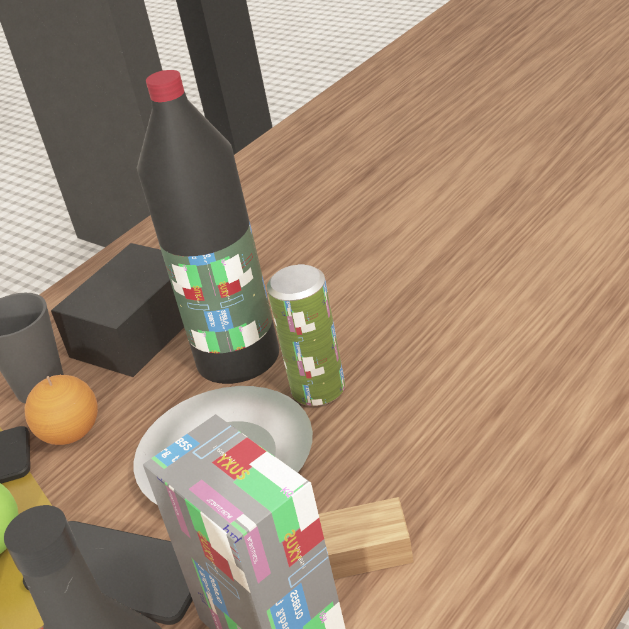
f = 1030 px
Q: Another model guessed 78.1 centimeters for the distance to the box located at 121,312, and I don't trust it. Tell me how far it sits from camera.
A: about 104.4 centimeters
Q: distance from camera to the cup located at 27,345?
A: about 100.4 centimeters
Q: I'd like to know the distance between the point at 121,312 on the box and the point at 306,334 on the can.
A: about 22.6 centimeters
